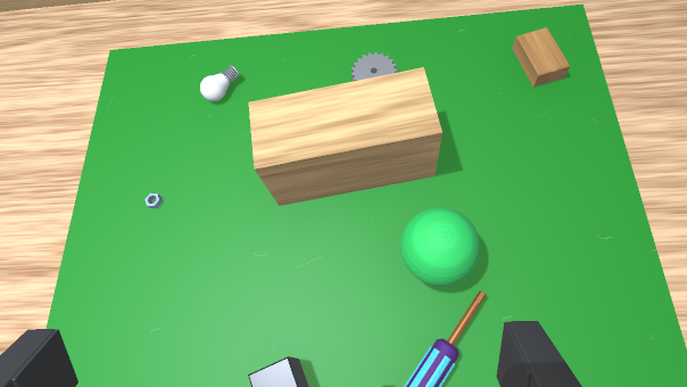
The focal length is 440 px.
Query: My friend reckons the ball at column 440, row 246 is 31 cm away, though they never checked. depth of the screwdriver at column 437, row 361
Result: about 32.8 cm
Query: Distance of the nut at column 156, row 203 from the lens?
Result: about 42.2 cm
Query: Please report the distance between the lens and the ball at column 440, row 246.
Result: about 32.1 cm
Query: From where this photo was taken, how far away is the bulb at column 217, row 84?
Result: about 44.9 cm
